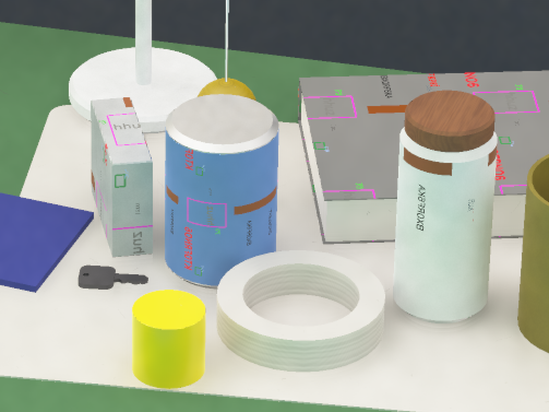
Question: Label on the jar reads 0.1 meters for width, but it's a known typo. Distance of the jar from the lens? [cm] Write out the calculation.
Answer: Actual span: about 6.1 cm
Edge pixels: (397, 204), (492, 209)
Apparent span = sqrt((492 - 397)^2 + (209 - 204)^2) = 95 px
Focal length: about 3700 px
Distance = focal length * actual span / apparent span = 3700 * 6.1 / 95 = 237.6 cm
